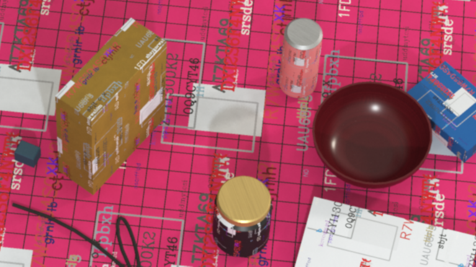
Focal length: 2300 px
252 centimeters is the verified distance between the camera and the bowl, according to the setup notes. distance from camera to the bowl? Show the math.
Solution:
Distance from the camera ~ 252.0 cm, as given
Answer: 252.0 cm
